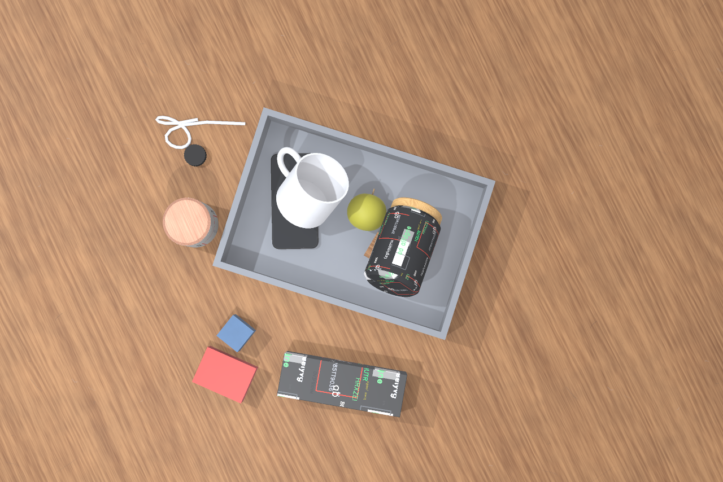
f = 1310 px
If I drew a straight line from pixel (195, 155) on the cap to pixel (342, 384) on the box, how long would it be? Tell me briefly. Roughly 0.44 m.
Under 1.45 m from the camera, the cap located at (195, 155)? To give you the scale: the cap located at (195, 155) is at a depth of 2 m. Nope
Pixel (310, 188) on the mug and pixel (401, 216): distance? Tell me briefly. Straight line: 0.16 m.
